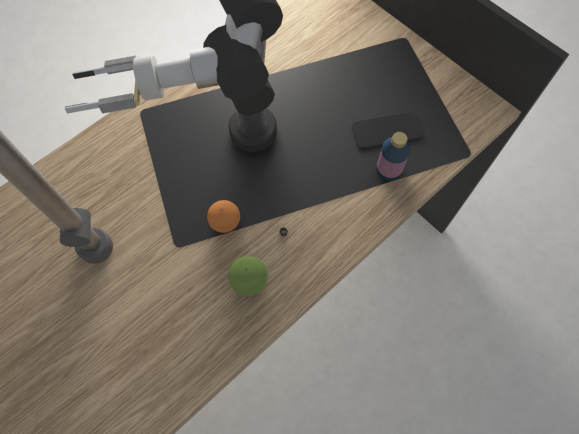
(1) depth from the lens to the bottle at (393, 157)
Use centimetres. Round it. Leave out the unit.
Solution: 104
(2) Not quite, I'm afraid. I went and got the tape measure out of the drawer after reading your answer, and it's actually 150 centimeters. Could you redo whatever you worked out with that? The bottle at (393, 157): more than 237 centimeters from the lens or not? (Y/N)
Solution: N
